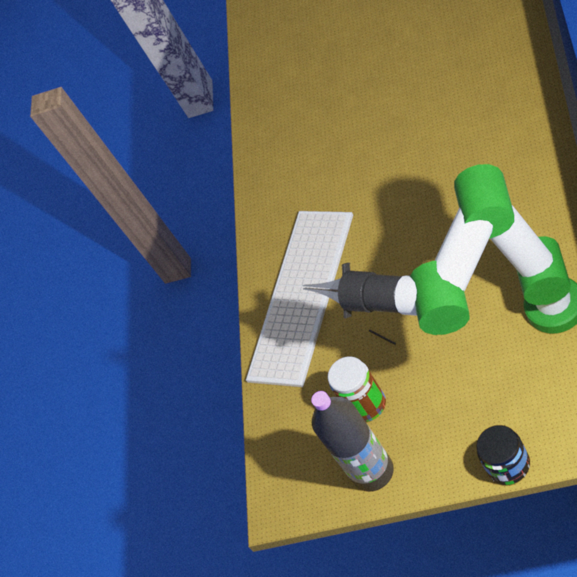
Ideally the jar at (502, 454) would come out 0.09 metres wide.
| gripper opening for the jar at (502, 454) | 0.08 metres |
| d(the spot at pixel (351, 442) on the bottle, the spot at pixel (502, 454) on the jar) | 0.28 metres |
